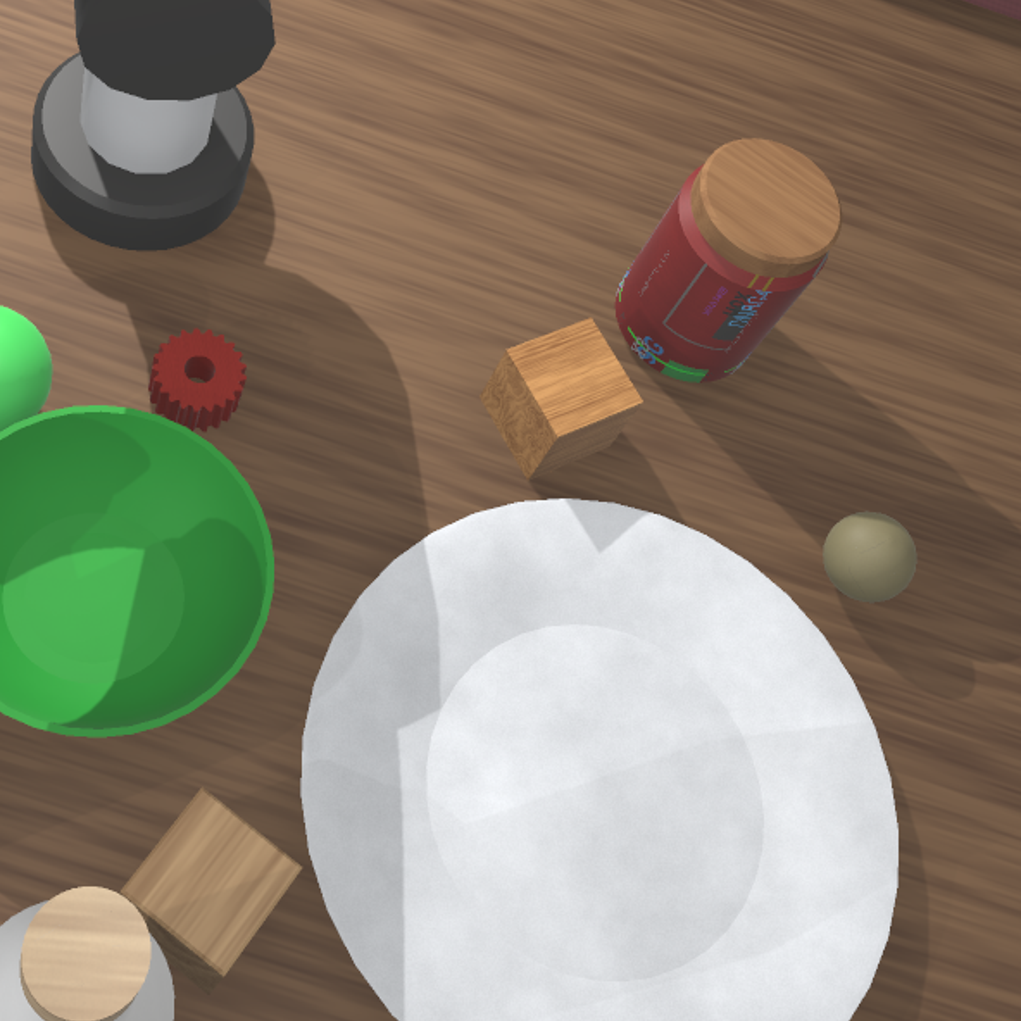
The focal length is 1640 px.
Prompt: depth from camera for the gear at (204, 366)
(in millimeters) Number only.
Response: 716

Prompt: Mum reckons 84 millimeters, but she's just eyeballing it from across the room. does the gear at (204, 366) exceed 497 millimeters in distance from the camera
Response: Yes.

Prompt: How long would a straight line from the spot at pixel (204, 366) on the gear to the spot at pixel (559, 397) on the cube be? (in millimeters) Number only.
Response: 155

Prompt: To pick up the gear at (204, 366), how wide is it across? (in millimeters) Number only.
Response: 39

